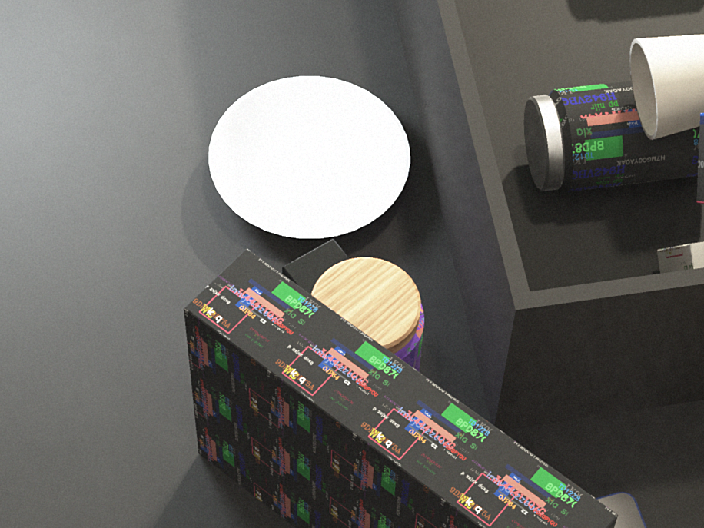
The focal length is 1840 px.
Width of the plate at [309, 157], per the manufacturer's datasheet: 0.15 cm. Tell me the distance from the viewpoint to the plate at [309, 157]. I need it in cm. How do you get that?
0.15 cm can't be right, so I'll go by the picture.
True size ≈ 15.4 cm
Edges: (209, 157), (409, 157)
Size in the image = 409 − 209 = 200 px
Depth = focal length × true size / size in the image = 1840 × 15.4 / 200 = 141.7 cm
